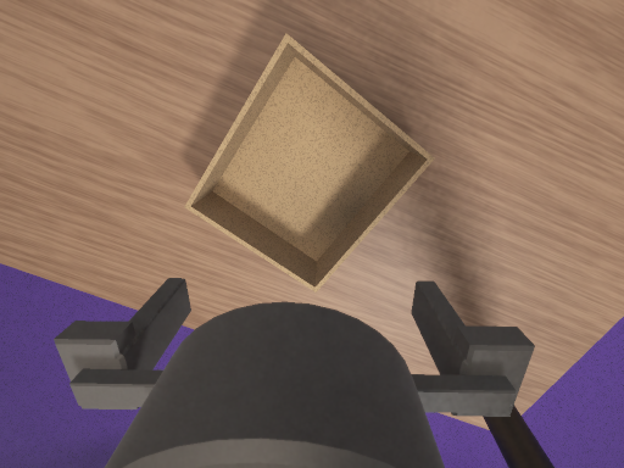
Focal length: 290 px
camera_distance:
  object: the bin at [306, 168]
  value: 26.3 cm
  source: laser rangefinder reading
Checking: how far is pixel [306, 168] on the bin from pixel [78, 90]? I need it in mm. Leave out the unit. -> 203
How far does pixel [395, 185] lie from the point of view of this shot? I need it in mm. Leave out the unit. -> 233
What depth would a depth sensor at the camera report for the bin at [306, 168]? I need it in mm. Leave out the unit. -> 263
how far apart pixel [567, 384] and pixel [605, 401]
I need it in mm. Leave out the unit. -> 167
